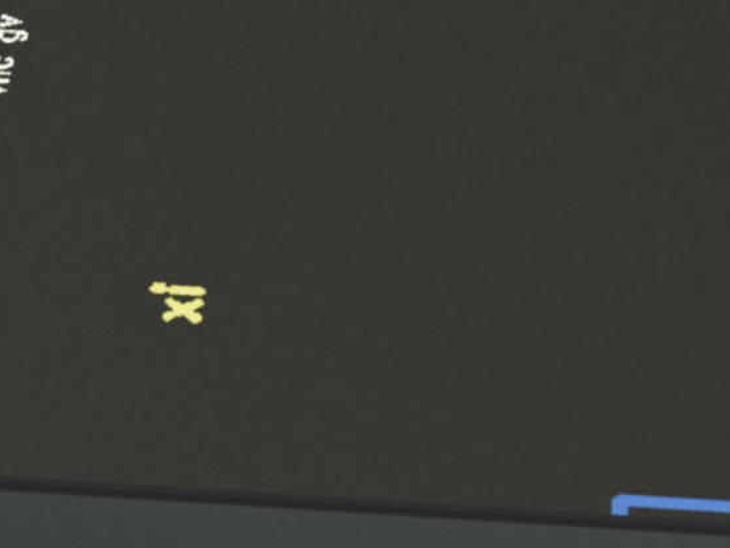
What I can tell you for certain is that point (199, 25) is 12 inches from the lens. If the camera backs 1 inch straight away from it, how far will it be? 13 inches
